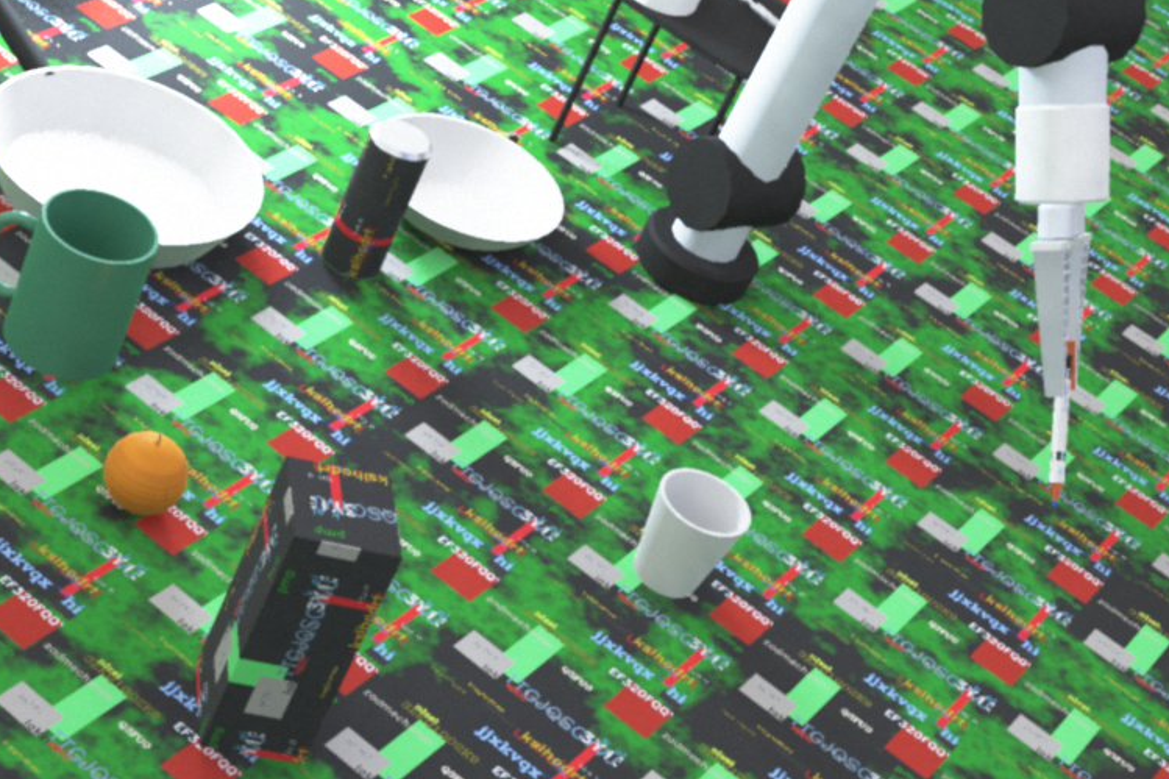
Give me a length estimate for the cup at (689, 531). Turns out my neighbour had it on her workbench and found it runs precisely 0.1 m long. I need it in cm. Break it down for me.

Physical size ≈ 10.0 cm (given)
Answer: 10.0 cm
